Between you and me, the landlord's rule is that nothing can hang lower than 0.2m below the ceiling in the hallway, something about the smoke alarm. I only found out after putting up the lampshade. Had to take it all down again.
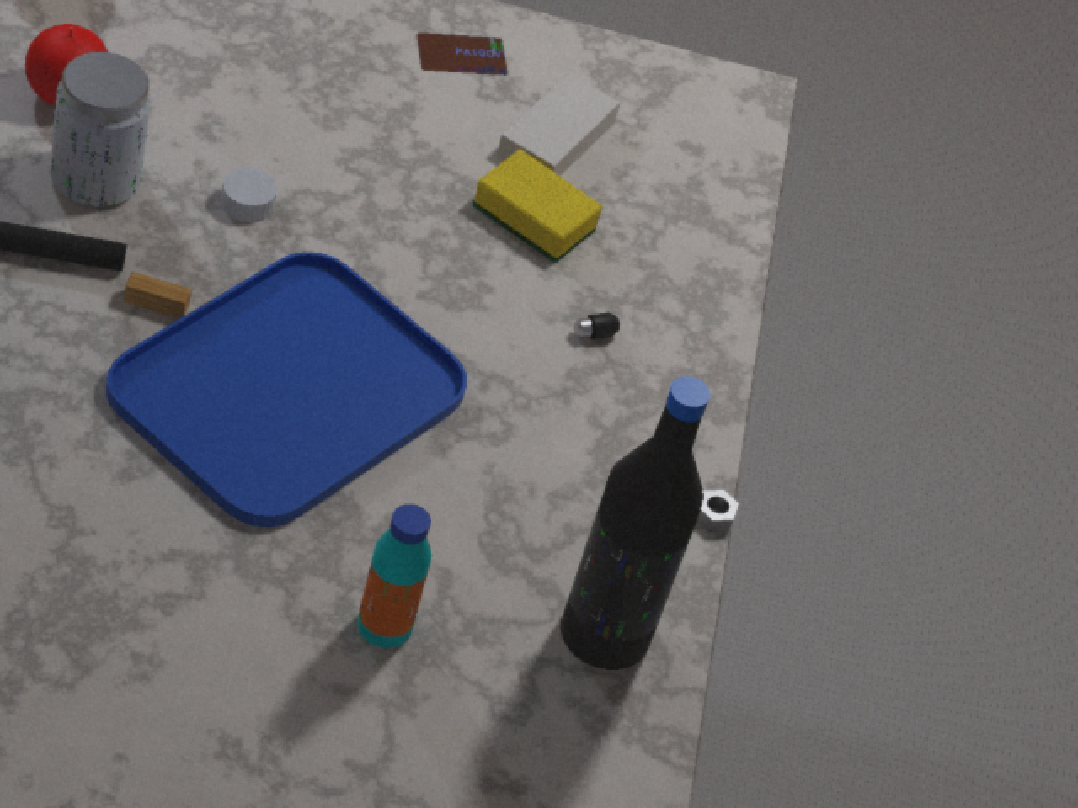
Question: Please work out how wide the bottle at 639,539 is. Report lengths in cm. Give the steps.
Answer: Distance from the camera ≈ 215.5 cm
Opposite edges: (598, 506), (689, 537)
Size in the image = sqrt((689 - 598)^2 + (537 - 506)^2) = 96 px
Focal length ≈ 2790 px
Actual size = distance from the camera * size in the image / focal length = 215.5 * 96 / 2790 = 7.4 cm
